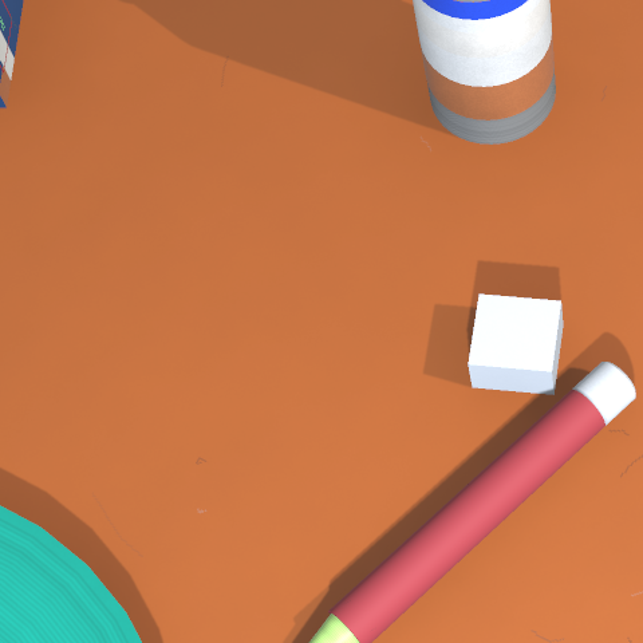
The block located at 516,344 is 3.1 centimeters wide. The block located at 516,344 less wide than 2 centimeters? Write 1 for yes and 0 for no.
0
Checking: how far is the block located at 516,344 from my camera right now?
64.8 centimeters
